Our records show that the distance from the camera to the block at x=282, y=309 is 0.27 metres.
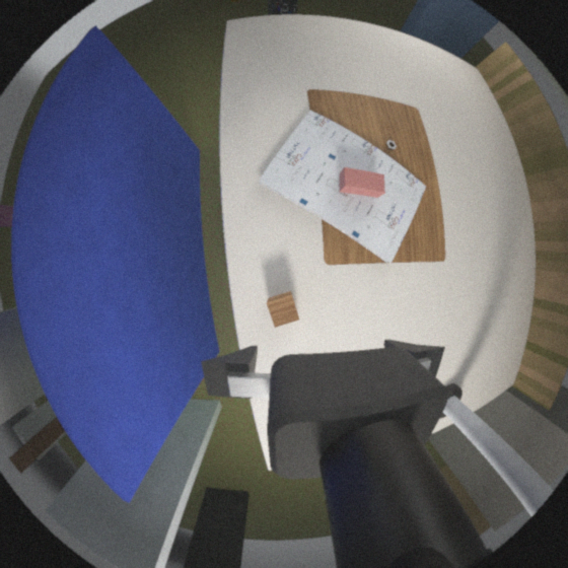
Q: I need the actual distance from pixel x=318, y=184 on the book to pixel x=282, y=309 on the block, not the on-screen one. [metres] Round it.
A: About 0.18 metres.
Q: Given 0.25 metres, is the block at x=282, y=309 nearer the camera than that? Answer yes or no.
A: No.
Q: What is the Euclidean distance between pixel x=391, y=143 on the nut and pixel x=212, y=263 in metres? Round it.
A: About 0.96 metres.
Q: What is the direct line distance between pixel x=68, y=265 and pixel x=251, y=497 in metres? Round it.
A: About 2.44 metres.
